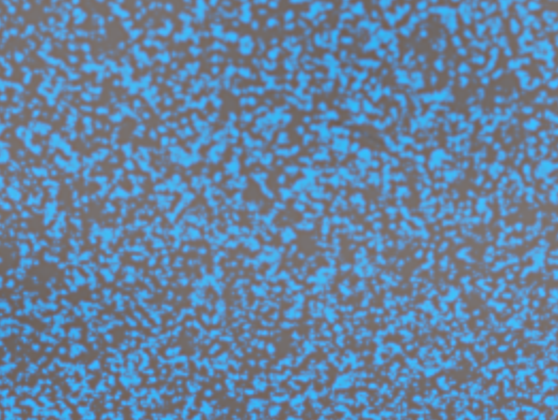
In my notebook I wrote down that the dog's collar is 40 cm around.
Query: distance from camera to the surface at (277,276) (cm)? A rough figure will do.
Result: 17 cm
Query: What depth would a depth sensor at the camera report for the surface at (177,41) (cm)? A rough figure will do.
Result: 15 cm
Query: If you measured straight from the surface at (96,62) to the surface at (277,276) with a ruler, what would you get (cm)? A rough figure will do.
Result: 5 cm
